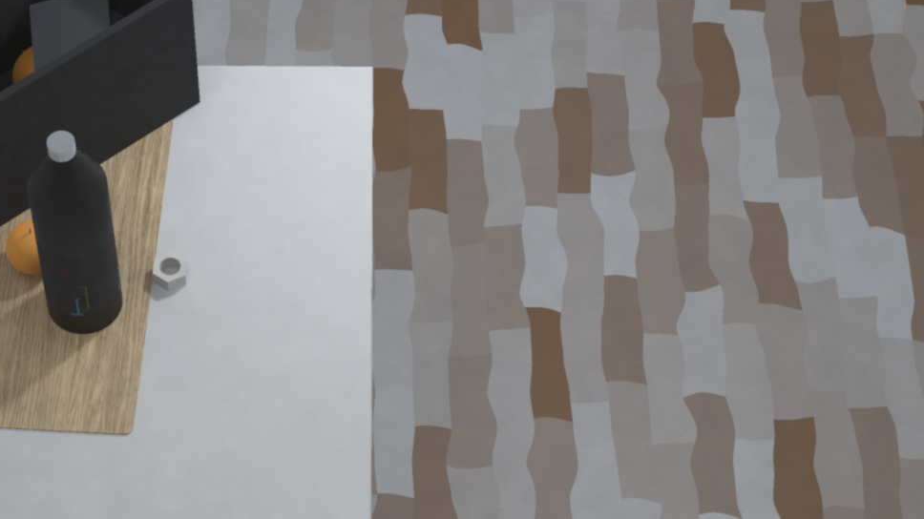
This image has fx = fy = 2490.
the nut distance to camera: 9.6 feet
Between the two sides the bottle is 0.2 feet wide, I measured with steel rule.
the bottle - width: 0.2 feet
